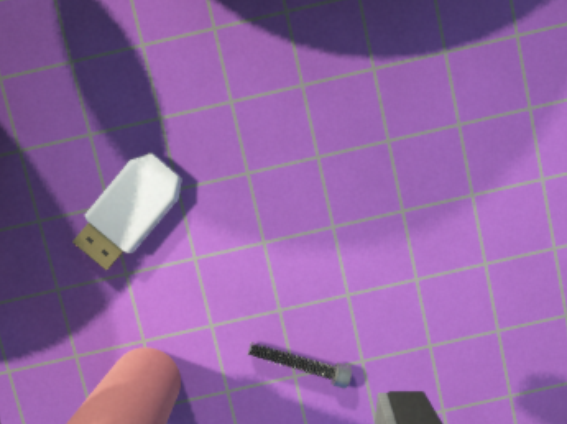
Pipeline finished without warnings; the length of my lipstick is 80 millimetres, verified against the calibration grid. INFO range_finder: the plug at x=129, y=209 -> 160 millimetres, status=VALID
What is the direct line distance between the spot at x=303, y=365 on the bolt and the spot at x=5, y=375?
Roughly 100 millimetres
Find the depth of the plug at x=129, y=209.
160 millimetres
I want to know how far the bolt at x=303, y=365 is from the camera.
Roughly 167 millimetres
